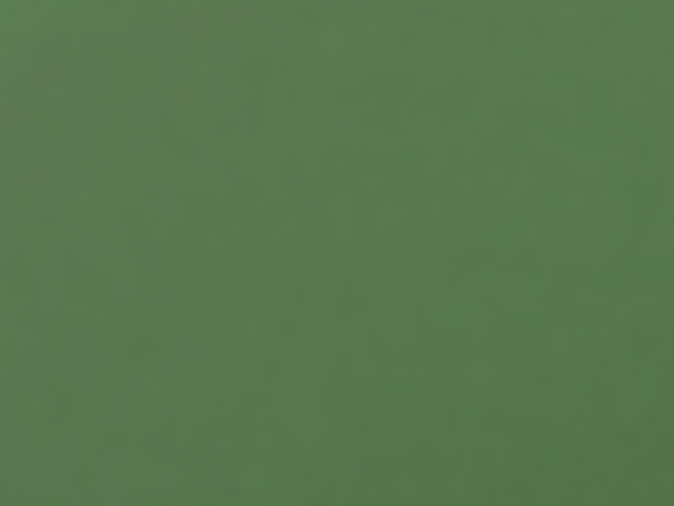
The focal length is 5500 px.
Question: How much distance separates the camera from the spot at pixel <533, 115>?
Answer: 42.2 centimeters.

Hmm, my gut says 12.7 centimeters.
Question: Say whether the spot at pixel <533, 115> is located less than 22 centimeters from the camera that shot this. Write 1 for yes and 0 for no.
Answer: 0

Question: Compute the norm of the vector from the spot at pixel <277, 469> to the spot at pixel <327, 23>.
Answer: 4.1 centimeters.

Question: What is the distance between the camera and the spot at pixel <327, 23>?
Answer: 39.9 centimeters.

